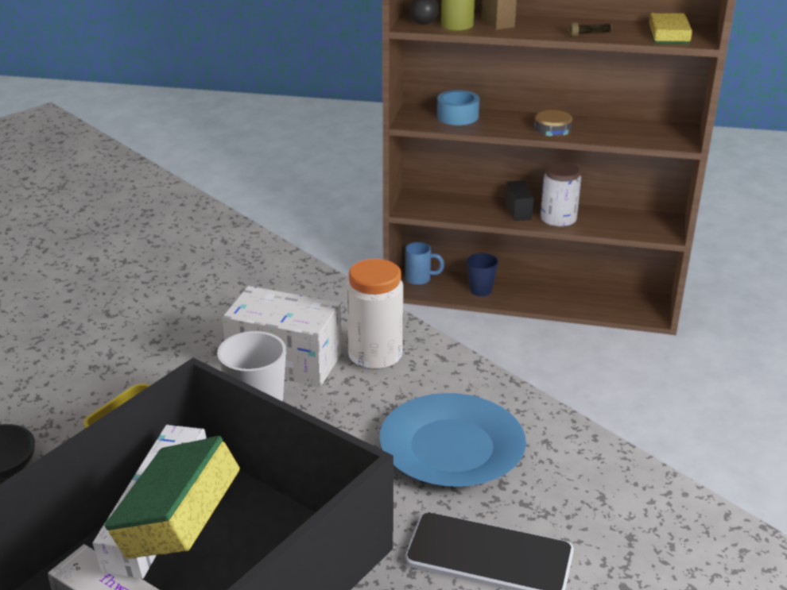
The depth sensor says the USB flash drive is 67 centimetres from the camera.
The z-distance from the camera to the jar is 127 centimetres.
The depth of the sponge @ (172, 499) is 93 centimetres.
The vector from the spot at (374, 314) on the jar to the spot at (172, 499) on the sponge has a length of 42 centimetres.
